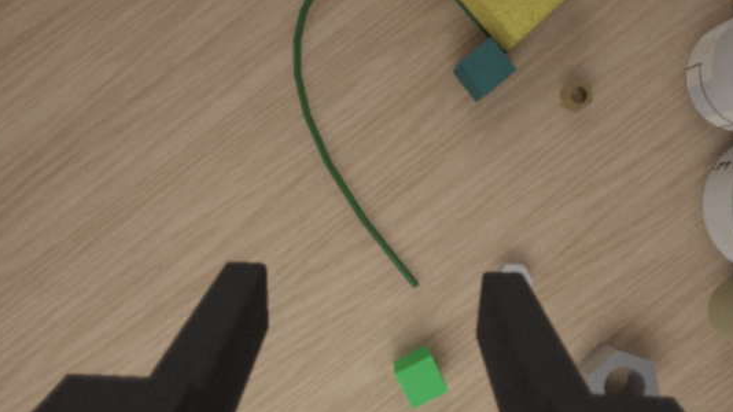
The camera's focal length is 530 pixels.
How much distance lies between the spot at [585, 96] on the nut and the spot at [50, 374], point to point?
about 37 cm
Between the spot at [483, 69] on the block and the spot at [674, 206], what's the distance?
about 15 cm
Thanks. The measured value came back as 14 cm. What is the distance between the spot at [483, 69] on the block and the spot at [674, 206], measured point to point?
14 cm
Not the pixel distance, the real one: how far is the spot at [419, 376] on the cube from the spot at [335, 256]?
about 8 cm
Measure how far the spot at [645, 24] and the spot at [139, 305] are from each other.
about 34 cm
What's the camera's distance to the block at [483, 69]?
about 28 cm
